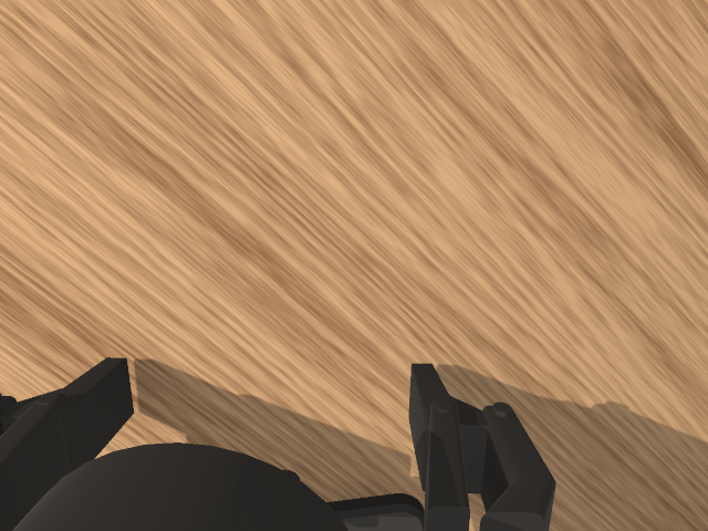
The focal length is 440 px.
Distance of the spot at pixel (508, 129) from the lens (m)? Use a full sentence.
The distance between the lens and the spot at pixel (508, 129) is 0.132 metres.

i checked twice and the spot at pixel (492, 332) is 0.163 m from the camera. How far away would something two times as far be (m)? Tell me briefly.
That comes to 0.326 metres.

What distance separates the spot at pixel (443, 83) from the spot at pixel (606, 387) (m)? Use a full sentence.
From the spot at pixel (443, 83) to the spot at pixel (606, 387) it is 0.129 metres.

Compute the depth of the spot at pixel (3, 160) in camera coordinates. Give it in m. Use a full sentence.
Relative to the camera, the spot at pixel (3, 160) sits at a depth of 0.146 metres.

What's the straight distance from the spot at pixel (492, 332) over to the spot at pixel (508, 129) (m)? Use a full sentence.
The segment joining the spot at pixel (492, 332) and the spot at pixel (508, 129) has a length of 0.072 metres.

